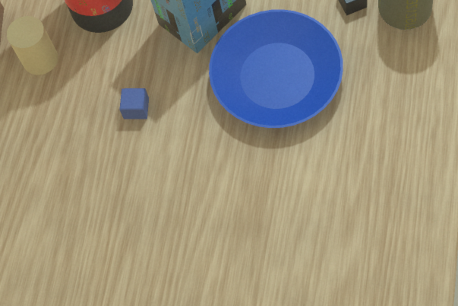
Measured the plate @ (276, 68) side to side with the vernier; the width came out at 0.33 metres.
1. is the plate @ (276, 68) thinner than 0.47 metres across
Yes
